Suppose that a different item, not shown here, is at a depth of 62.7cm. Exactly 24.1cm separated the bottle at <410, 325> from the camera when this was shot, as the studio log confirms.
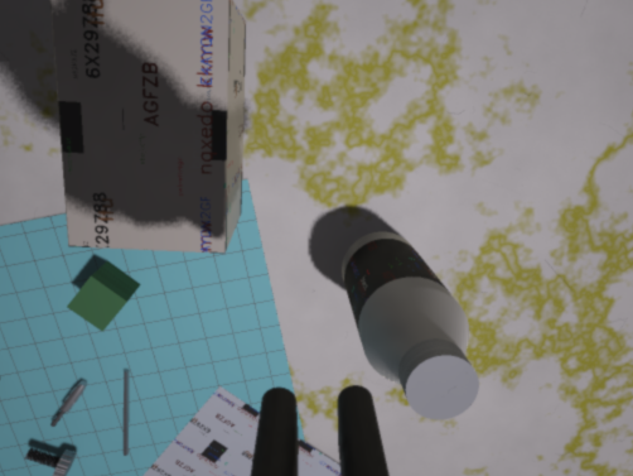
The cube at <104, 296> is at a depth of 32.5cm.
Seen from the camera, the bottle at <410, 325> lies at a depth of 24.1cm.
